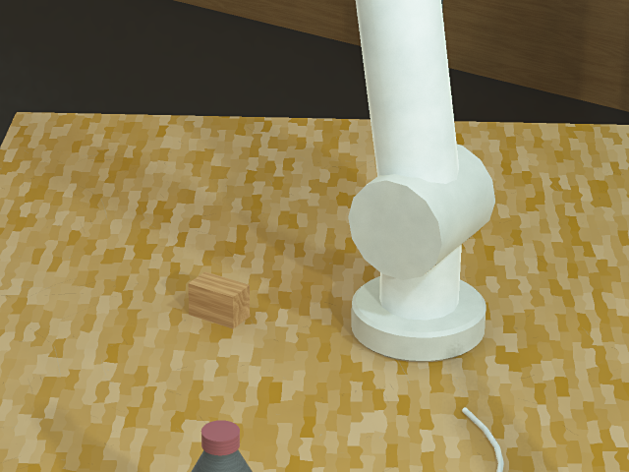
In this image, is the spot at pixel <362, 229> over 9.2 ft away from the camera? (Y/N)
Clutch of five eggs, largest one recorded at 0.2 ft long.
N.
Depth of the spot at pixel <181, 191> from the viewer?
Its depth is about 7.2 ft.
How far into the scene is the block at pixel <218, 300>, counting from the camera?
Approximately 6.2 ft.
